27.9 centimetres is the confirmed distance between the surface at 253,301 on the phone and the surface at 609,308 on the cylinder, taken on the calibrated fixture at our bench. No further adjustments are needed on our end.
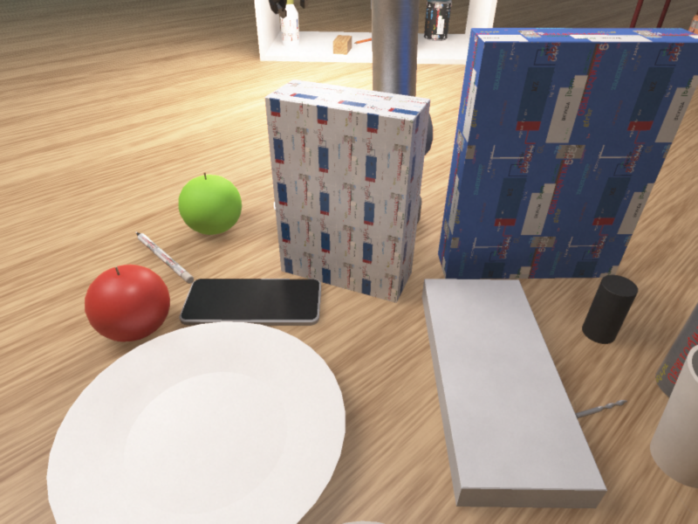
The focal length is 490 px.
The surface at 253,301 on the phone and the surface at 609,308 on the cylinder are 27.9 centimetres apart.
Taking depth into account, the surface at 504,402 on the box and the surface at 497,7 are 150.4 centimetres apart.
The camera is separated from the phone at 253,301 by 41.2 centimetres.
